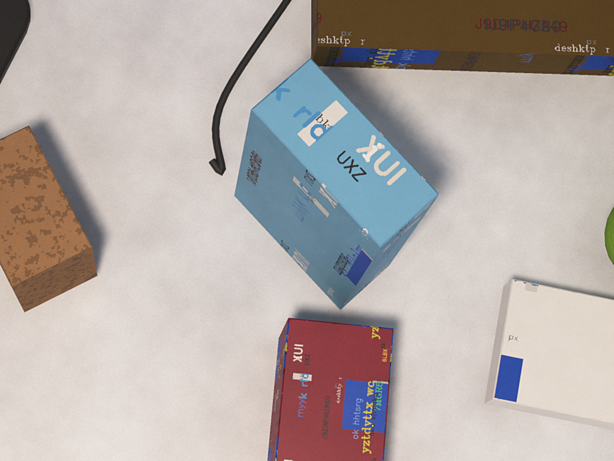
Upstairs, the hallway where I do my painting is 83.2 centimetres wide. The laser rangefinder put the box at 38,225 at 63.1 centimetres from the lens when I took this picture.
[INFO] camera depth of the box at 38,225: 63.1 centimetres
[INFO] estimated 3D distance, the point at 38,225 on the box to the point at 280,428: 12.3 centimetres
